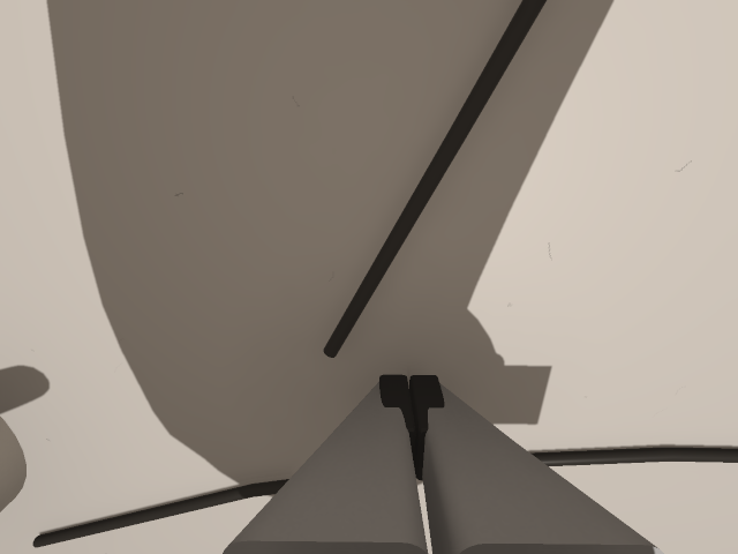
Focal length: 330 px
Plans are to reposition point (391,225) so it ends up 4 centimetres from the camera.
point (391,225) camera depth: 7.8 centimetres.
